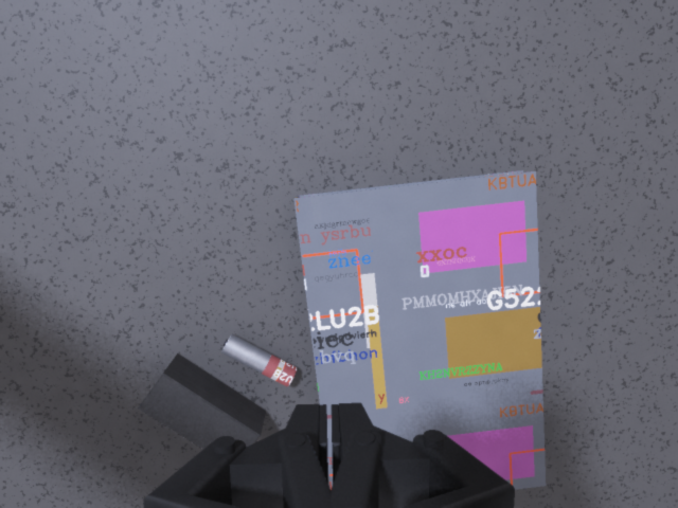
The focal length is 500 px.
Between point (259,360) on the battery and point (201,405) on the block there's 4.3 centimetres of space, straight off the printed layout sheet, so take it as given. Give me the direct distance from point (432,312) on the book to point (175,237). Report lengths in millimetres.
167 mm.
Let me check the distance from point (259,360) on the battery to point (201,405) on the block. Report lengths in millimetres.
43 mm.
